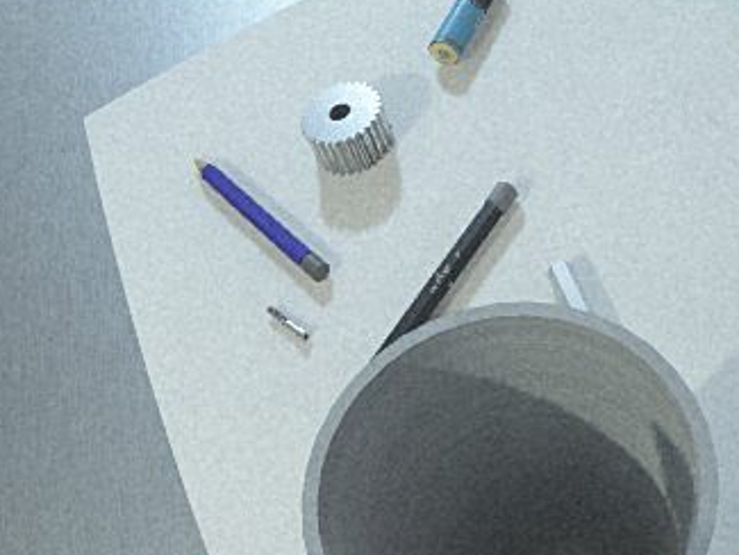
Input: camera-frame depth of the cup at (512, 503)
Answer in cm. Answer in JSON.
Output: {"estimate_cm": 22.3}
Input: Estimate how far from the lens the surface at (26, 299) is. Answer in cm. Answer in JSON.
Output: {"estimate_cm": 37.6}
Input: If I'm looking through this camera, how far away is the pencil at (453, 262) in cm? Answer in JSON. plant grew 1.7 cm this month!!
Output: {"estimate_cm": 30.7}
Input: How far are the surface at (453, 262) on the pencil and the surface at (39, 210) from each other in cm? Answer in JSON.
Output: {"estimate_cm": 21.2}
